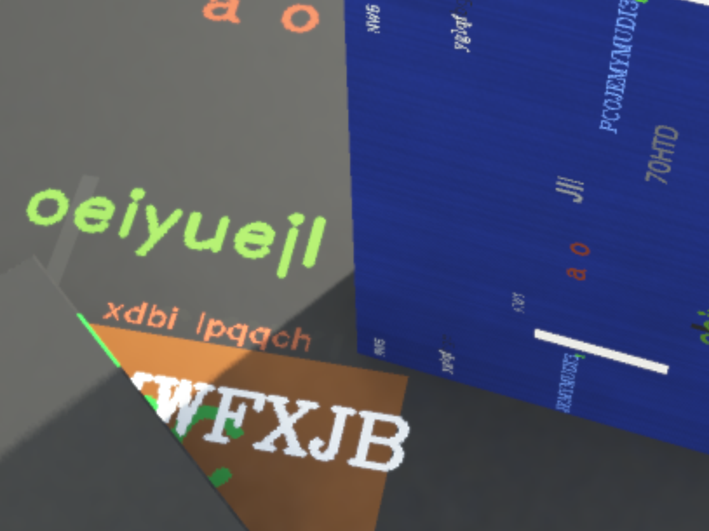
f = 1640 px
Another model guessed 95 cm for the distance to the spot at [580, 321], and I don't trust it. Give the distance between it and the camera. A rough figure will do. About 31 cm.
